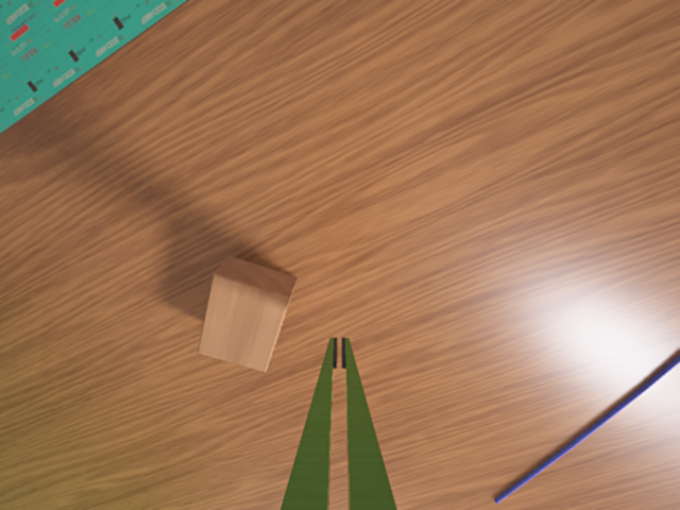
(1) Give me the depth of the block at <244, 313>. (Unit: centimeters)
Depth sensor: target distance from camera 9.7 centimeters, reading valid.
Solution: 9.7 centimeters.
